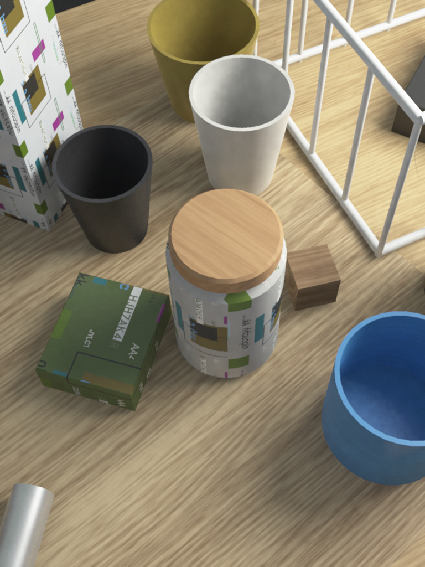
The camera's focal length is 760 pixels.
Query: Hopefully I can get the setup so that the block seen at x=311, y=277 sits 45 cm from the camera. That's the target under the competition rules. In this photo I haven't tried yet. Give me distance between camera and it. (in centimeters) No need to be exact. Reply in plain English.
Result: The camera sees the block seen at x=311, y=277 at a depth of 54 cm.
